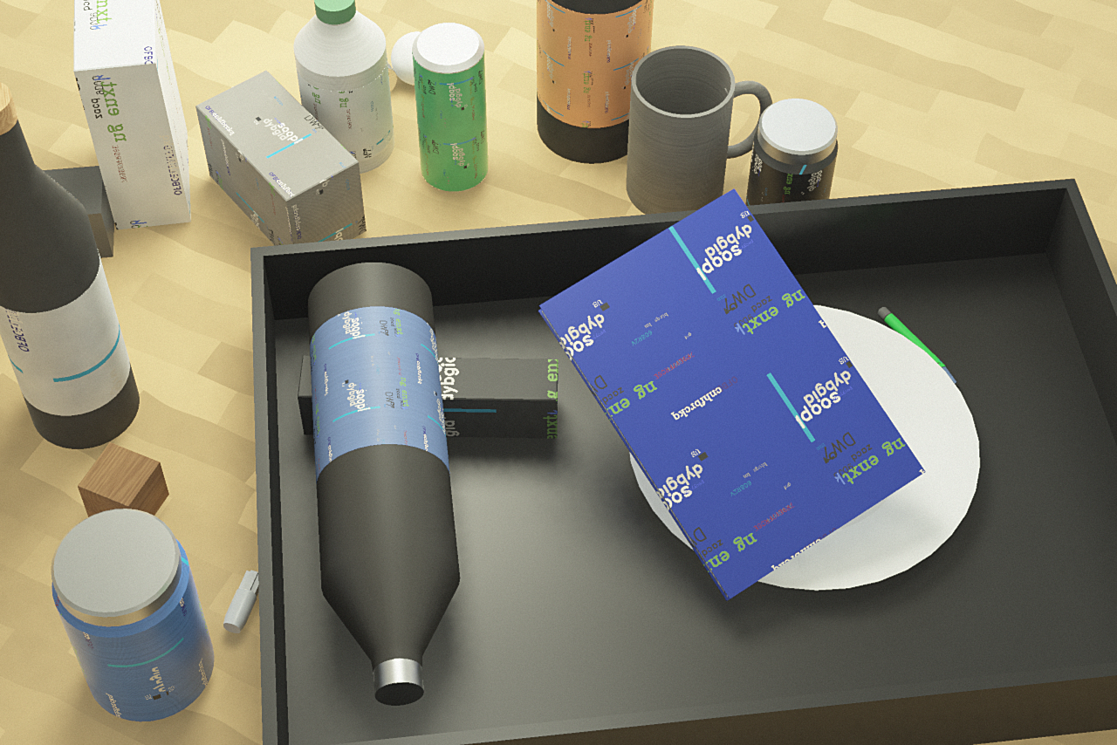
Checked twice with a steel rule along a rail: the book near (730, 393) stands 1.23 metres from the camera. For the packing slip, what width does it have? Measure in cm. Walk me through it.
Distance from the camera = 123.0 cm (as stated)
Edge pixels: (631, 454), (827, 327)
Apparent span = sqrt((827 - 631)^2 + (454 - 327)^2) = 234 px
Focal length: about 1860 px
True span = distance from the camera * apparent span / focal length = 123.0 * 234 / 1860 = 15.5 cm
